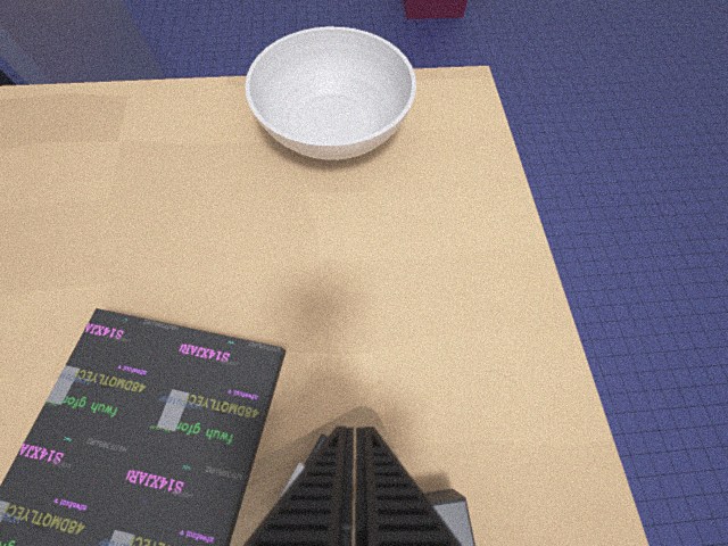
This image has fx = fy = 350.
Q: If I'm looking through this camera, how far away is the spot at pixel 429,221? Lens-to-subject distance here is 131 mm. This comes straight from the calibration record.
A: The depth is 131 mm.
